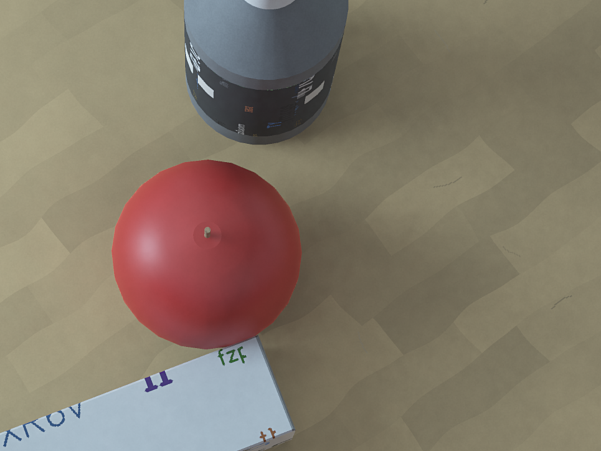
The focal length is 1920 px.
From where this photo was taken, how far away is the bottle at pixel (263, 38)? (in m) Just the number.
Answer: 0.785
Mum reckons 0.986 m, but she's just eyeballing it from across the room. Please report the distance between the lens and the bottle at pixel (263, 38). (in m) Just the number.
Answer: 0.785
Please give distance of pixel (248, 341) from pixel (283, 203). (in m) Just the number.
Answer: 0.062
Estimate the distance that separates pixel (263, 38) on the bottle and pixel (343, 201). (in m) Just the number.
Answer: 0.133
